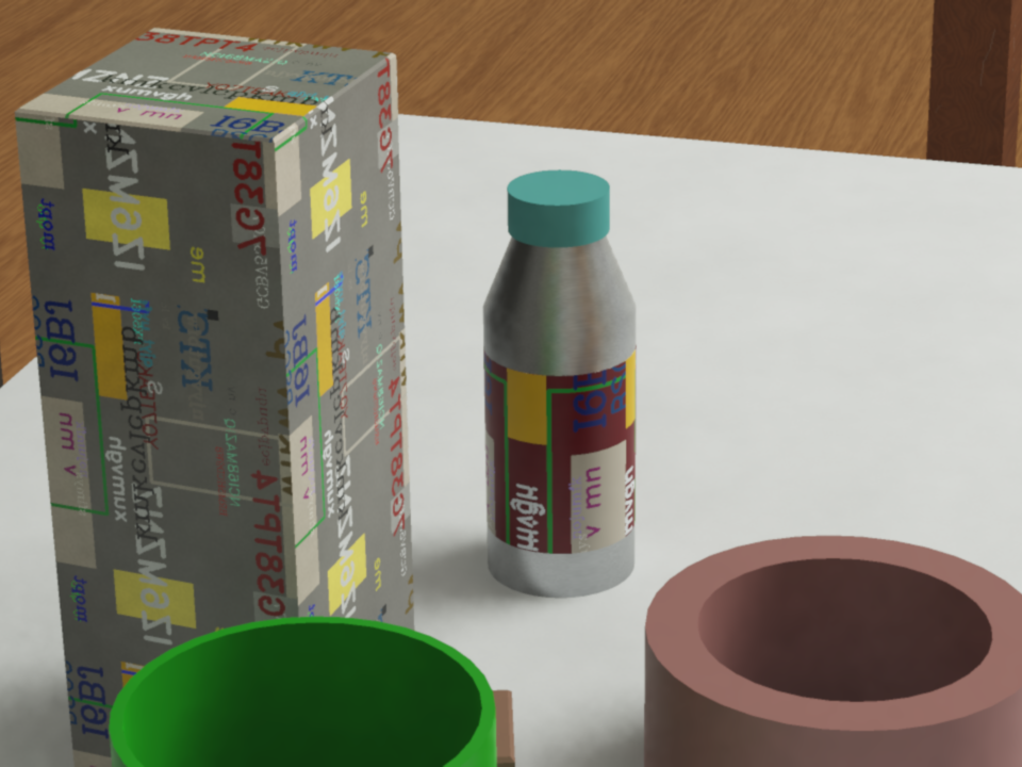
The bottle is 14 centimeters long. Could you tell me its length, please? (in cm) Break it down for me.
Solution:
True size = 14.0 cm (your figure)
There's nothing to calculate: the length is 14.0 cm.
